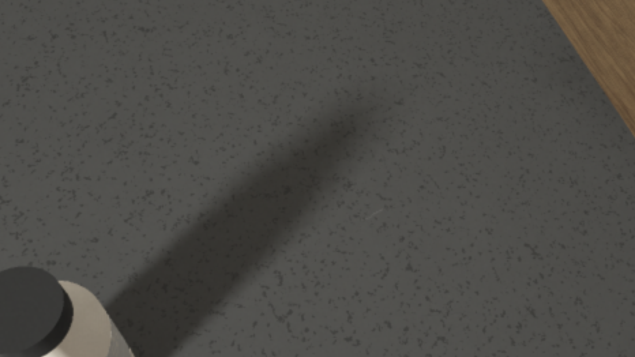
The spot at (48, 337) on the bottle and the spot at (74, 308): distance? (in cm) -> 2cm
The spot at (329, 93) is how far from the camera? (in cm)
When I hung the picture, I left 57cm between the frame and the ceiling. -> 39.7cm
